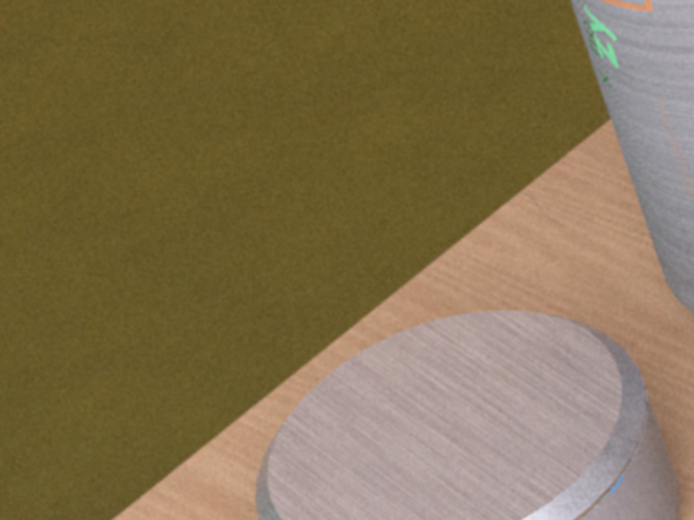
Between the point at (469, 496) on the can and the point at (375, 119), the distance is 1.519 m.
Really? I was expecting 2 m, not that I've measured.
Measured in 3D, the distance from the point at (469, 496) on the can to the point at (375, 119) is 1.519 m.
